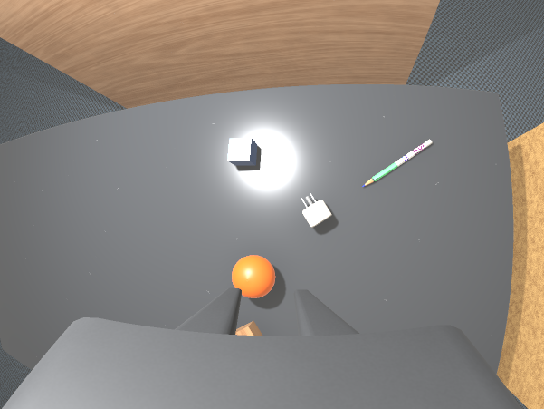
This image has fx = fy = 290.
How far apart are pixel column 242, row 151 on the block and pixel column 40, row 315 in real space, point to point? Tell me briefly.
605 millimetres
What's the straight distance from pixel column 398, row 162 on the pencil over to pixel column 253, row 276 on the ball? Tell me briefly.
approx 239 millimetres
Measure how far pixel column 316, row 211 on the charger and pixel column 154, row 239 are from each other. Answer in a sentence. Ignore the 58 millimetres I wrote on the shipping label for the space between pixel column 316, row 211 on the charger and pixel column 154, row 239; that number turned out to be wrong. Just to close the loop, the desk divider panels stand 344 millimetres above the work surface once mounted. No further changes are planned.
That's roughly 259 millimetres.
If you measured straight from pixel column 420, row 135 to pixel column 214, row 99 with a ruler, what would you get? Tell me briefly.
Looks like 316 millimetres.
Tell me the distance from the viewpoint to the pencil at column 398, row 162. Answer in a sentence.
I'd estimate 367 millimetres.
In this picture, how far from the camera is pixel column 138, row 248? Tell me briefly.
447 millimetres.
